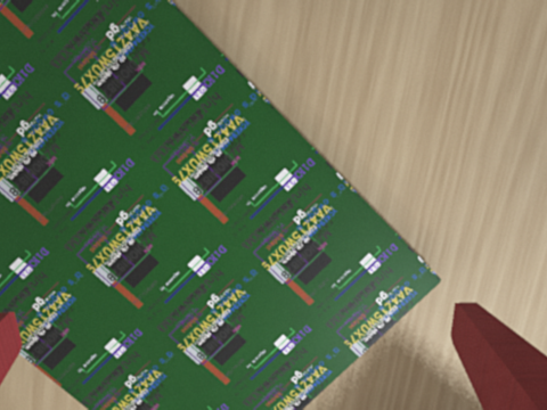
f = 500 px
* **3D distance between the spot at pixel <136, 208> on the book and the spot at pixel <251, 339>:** 0.08 meters.
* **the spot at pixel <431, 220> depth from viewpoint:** 0.24 meters.
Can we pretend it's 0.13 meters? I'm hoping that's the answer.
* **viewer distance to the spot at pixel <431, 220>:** 0.24 meters.
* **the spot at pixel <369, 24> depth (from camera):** 0.22 meters.
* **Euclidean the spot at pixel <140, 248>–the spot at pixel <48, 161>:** 0.05 meters.
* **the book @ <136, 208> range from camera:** 0.21 meters.
